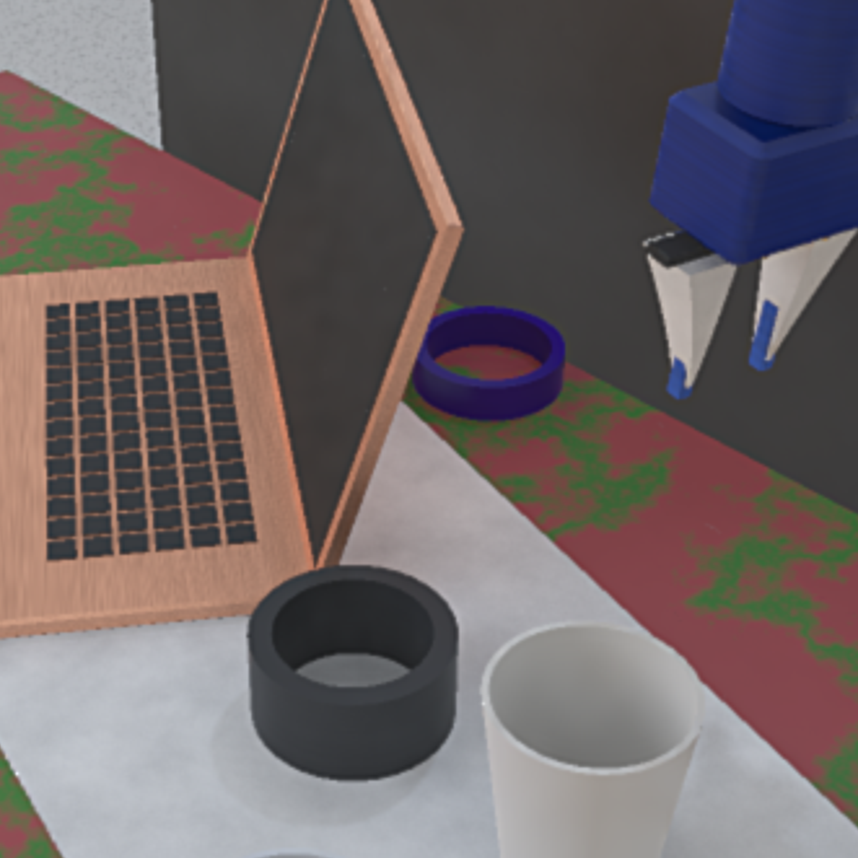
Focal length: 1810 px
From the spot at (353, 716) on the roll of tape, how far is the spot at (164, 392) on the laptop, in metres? 0.327 m
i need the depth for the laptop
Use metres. 1.077 m
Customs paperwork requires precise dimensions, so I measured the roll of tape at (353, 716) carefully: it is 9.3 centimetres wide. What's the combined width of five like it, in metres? 0.465 m
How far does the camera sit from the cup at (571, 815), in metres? 0.699 m
